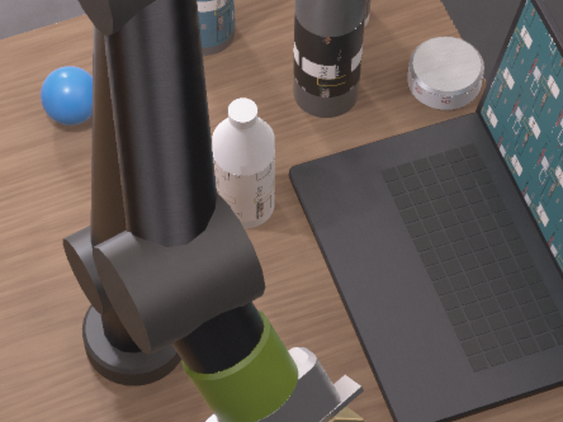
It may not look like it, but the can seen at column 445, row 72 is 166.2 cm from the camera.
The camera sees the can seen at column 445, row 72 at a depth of 166.2 cm.
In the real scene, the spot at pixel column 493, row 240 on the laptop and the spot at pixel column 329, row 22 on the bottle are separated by 25.6 cm, point to point.
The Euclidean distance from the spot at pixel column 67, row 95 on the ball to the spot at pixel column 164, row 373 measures 29.7 cm.
